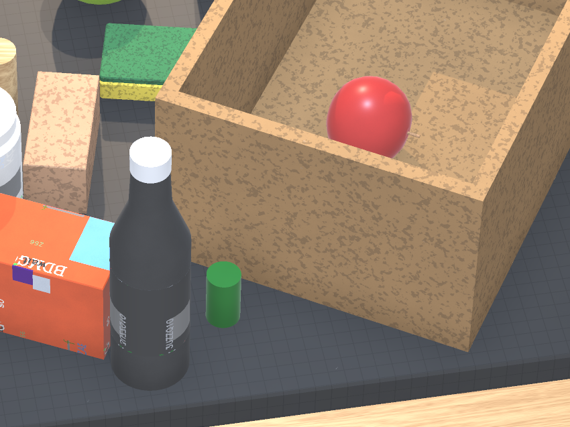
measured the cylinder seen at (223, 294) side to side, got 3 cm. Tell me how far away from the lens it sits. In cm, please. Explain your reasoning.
Real size = 3.0 cm (your figure)
Edges: (206, 294), (240, 294)
Size in pixels = 240 - 206 = 34 px
Focal length ≈ 3810 px
Depth = focal length · real size / size in pixels = 3810 · 3.0 / 34 = 336.2 cm
